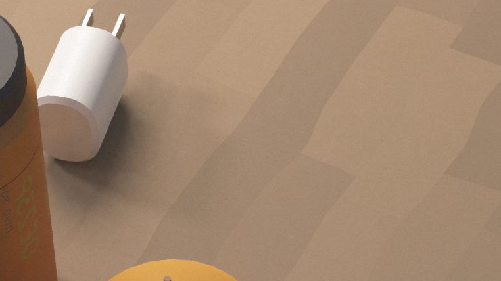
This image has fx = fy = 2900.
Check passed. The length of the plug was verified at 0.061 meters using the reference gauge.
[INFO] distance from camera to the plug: 1.27 meters
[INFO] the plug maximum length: 0.061 meters
